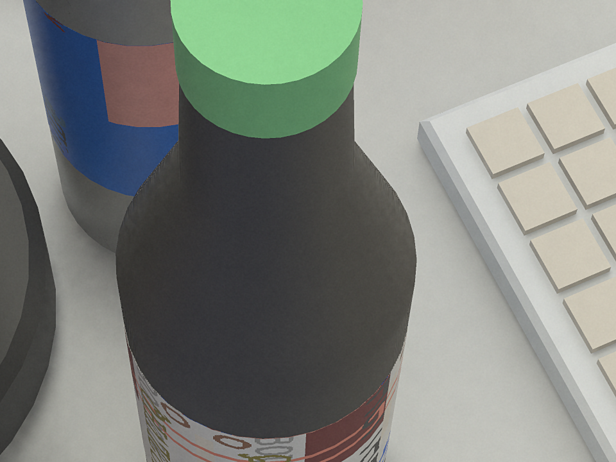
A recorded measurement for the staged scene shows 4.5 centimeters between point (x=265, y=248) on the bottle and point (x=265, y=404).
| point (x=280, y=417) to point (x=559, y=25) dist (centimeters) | 23.5 |
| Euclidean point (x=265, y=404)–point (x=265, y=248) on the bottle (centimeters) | 4.5 |
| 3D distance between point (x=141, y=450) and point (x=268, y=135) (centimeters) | 22.4 |
